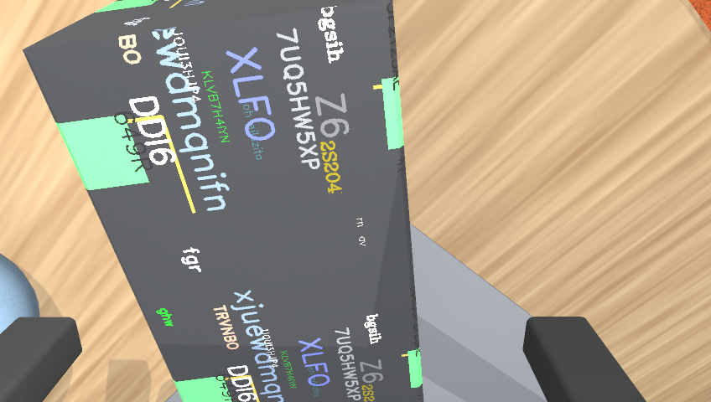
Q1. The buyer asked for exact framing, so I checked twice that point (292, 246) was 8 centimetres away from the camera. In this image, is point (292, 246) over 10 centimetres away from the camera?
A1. no

